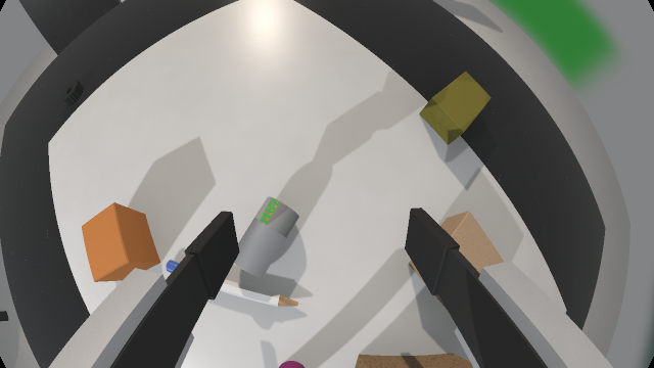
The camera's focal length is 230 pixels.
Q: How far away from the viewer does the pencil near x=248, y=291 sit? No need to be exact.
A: The range from the camera to the pencil near x=248, y=291 is 14 cm.
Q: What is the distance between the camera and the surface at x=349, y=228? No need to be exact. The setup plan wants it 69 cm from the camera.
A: The distance from the camera to the surface at x=349, y=228 is 17 cm.
